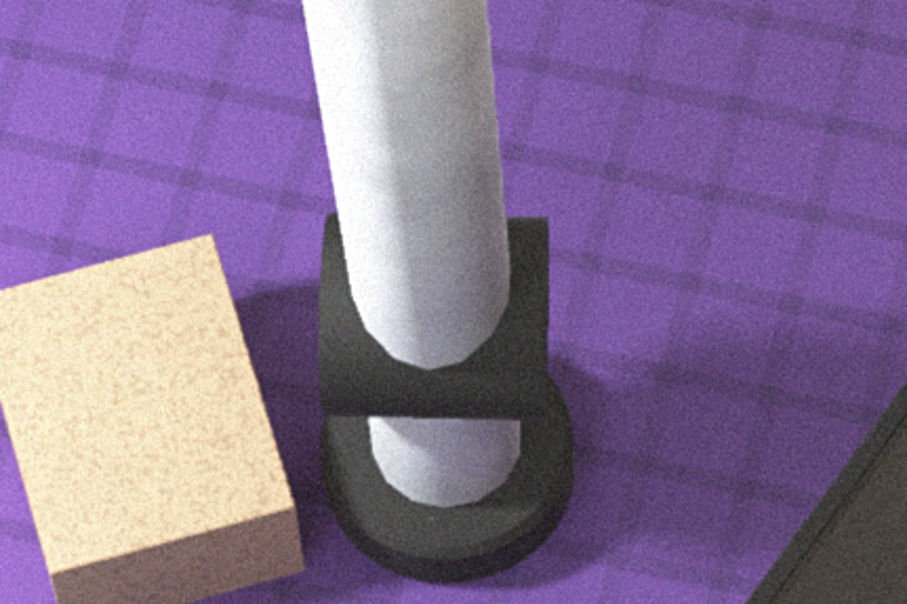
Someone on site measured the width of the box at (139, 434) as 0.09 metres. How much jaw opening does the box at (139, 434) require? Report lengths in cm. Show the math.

Physical size ≈ 9.0 cm, as given
So the width is 9.0 cm.
